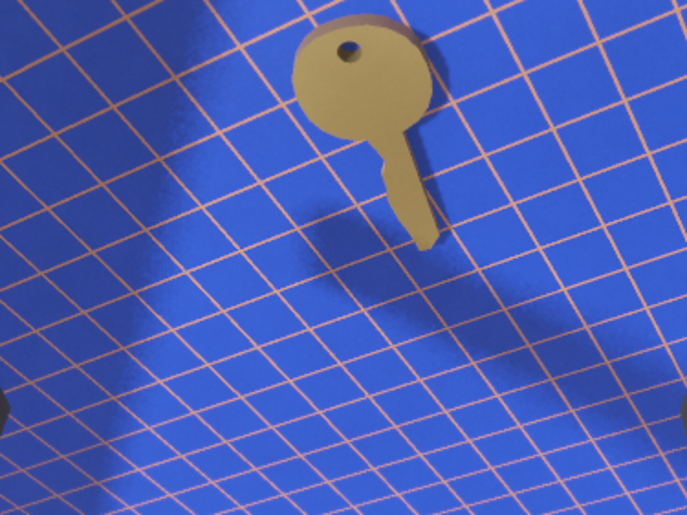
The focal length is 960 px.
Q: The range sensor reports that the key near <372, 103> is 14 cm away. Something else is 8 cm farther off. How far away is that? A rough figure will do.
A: 22 cm
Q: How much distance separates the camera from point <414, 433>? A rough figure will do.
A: 20 cm
